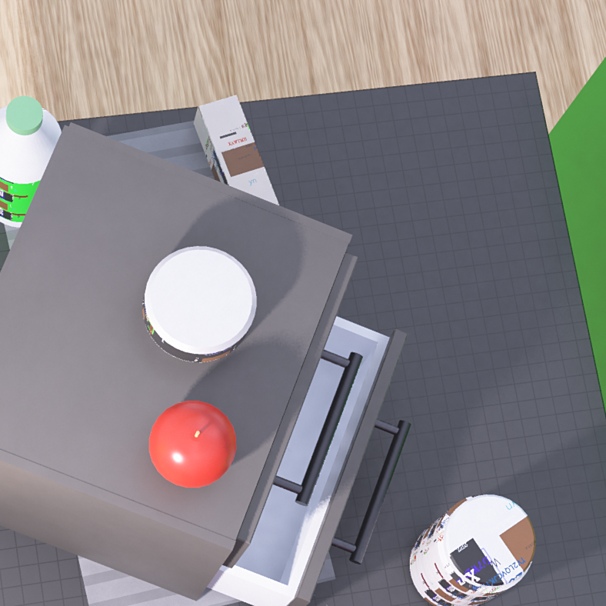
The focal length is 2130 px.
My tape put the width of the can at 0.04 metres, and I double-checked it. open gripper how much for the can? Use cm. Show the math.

Physical span = 4.0 cm (your figure)
There's nothing to calculate: the width is 4.0 cm.
